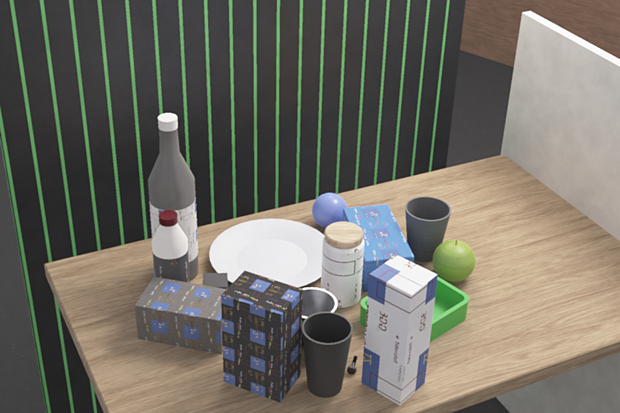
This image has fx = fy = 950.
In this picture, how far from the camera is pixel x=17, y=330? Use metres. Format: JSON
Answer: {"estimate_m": 2.46}
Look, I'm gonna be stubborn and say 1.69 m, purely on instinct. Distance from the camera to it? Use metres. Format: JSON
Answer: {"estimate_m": 2.46}
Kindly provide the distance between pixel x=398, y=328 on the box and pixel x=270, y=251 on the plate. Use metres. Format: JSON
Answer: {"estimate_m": 0.44}
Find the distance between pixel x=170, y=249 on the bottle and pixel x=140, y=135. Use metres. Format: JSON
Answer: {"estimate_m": 0.45}
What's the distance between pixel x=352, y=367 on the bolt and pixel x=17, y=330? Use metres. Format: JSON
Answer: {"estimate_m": 1.32}
